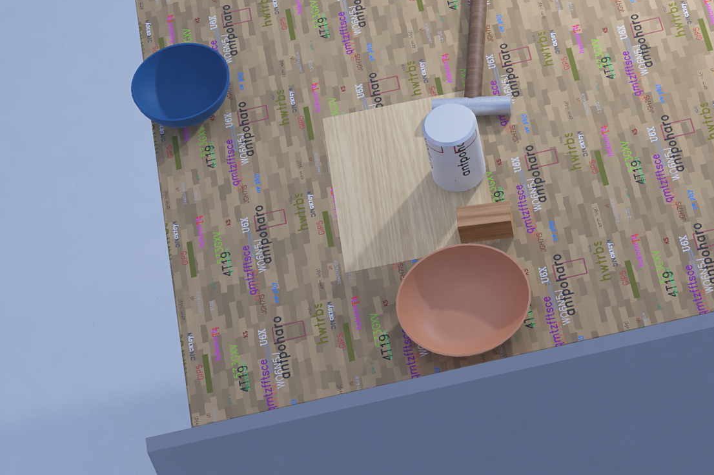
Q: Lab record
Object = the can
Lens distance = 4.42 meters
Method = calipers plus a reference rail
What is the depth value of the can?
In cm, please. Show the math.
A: Depth: about 442.0 cm (from the question)
Answer: 442.0 cm
